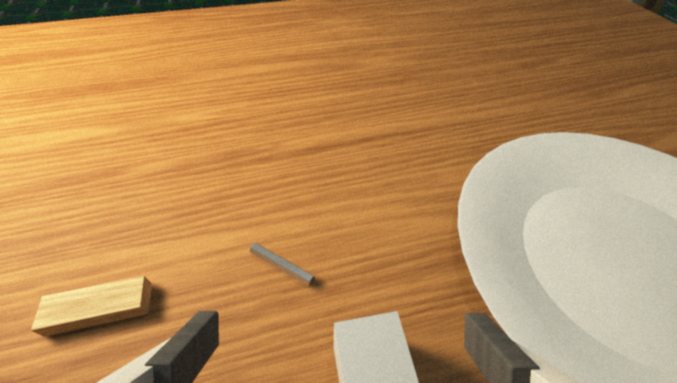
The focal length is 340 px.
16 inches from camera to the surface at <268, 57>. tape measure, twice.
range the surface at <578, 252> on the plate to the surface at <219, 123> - 12.5 inches
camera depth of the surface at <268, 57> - 16 inches
